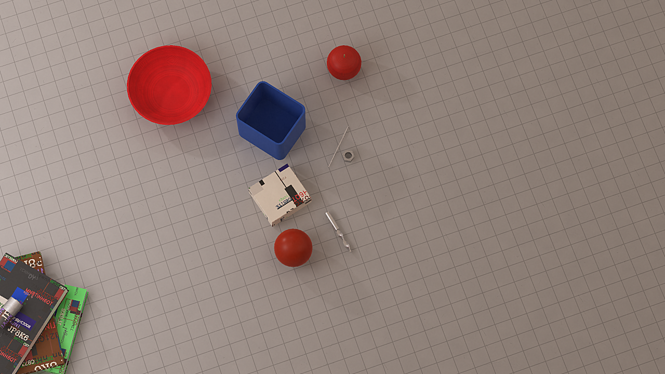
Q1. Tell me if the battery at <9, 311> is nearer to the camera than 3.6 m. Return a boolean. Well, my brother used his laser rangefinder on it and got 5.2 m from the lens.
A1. false

